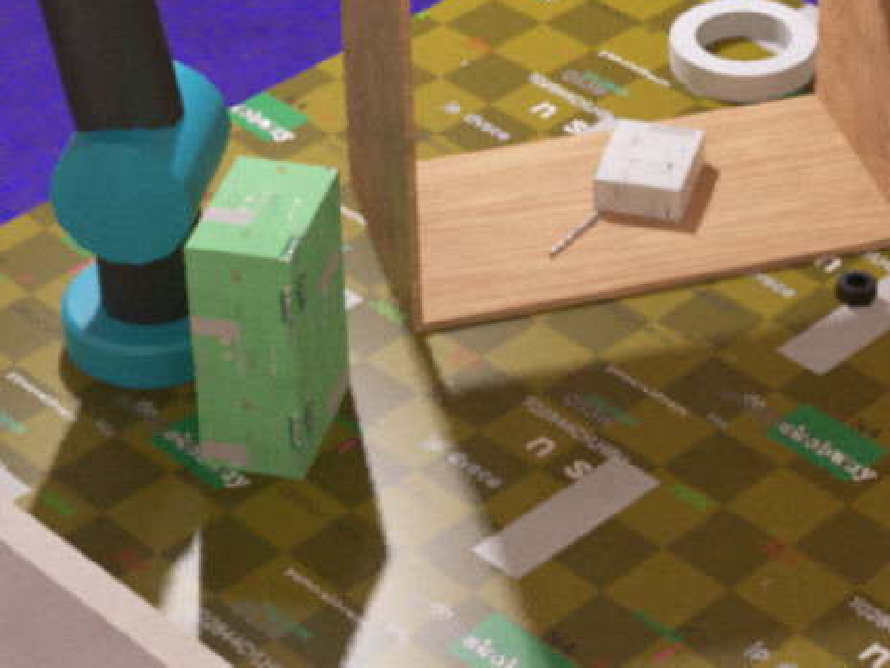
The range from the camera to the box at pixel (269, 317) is 2 m.
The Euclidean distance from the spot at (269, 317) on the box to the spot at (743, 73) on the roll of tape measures 0.6 m.
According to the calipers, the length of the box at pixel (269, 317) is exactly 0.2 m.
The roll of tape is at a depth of 2.4 m.
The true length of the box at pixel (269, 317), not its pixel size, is 0.2 m.
